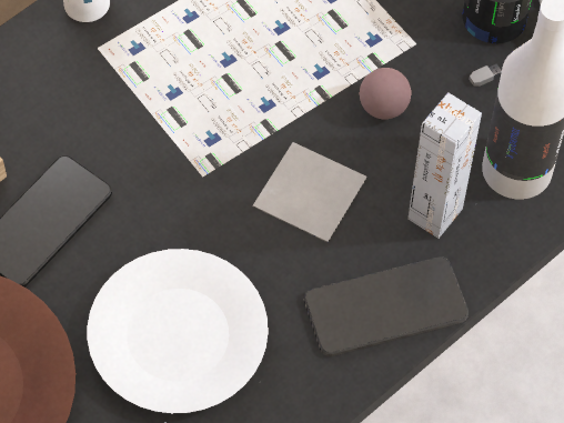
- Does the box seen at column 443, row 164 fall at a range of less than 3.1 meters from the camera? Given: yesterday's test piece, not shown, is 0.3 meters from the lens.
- Yes.
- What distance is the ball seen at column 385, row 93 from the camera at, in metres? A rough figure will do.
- 2 meters.
